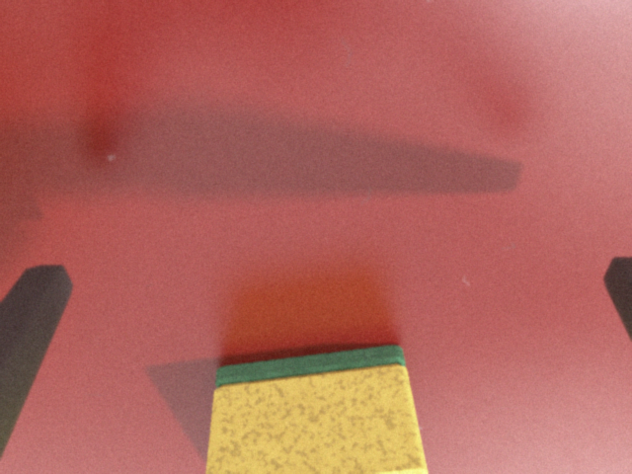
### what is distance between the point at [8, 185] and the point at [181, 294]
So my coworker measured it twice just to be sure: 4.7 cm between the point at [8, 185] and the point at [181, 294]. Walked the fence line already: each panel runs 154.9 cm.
4.7 cm

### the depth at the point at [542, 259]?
about 13.4 cm

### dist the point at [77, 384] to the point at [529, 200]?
about 13.9 cm

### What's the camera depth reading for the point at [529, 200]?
about 12.1 cm

